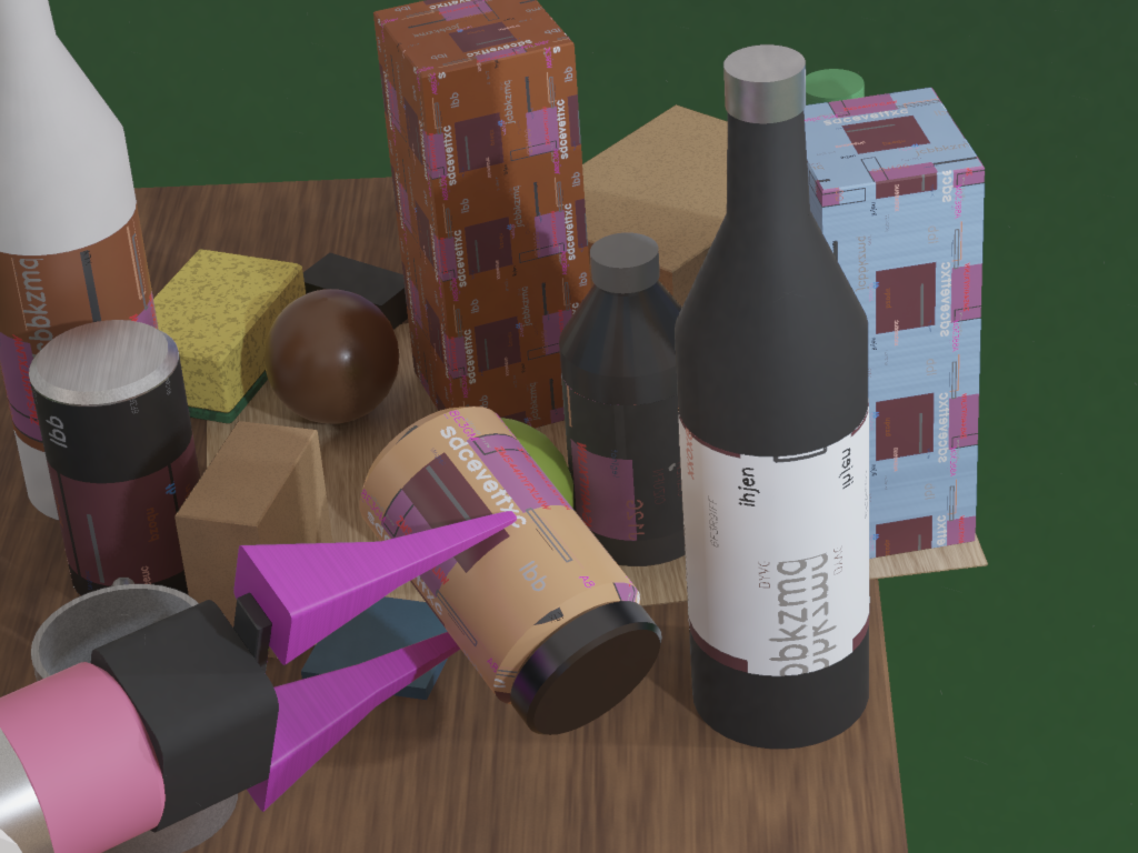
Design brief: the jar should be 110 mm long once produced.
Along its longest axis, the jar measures 133 mm.
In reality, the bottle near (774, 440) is 74 mm wide.
